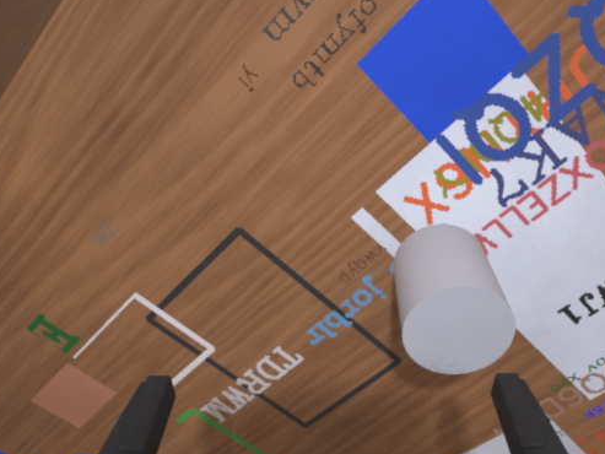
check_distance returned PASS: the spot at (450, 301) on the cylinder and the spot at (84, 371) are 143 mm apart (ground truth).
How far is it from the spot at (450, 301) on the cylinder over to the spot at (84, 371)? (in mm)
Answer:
143
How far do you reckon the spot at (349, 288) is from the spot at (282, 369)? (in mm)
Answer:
44
